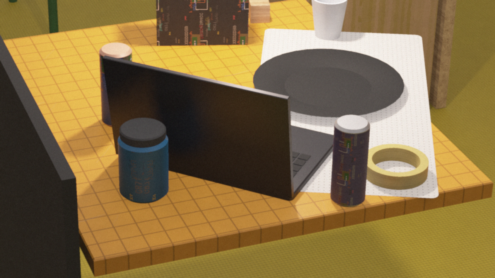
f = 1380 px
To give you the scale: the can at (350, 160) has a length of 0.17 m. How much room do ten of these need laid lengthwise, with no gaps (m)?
1.7
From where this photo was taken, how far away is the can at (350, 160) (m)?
2.44
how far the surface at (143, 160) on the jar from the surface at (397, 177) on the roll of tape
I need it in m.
0.47
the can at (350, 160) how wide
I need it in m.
0.06
